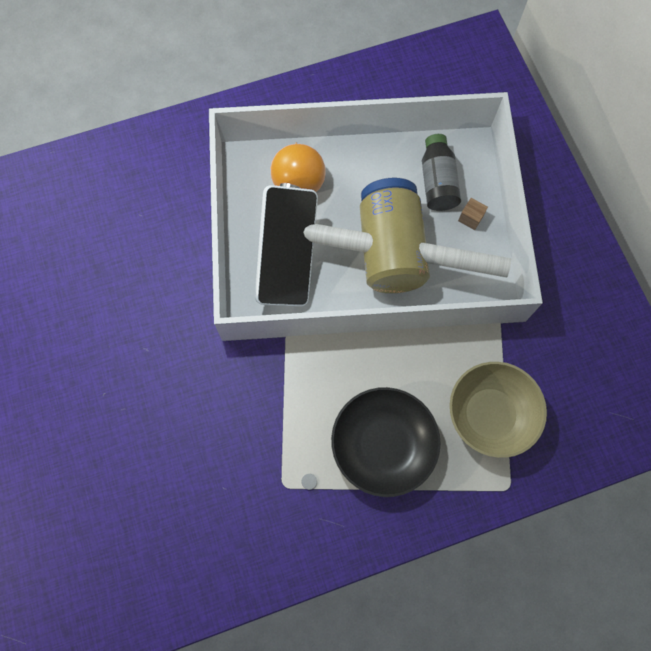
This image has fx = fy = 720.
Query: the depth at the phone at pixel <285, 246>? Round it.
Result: Close to 91 centimetres.
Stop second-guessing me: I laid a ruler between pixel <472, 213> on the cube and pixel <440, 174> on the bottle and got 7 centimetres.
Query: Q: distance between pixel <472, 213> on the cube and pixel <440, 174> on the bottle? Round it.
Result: Straight line: 7 centimetres.
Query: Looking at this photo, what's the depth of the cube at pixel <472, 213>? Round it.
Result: 99 centimetres.
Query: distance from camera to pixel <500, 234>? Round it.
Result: It's 101 centimetres away.
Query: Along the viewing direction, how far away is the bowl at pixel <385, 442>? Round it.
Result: The camera is 92 centimetres from the bowl at pixel <385, 442>.
